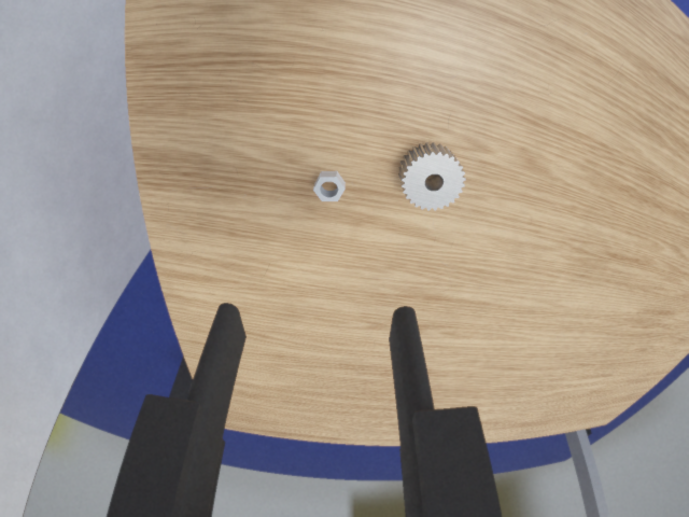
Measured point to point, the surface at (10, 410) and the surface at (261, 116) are 25.4 in apart.
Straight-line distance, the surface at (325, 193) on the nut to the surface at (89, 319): 27.8 in.
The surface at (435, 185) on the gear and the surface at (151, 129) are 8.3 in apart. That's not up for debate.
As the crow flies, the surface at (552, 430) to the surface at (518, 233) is 24.1 in.
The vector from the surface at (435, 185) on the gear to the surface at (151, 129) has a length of 8.3 in.
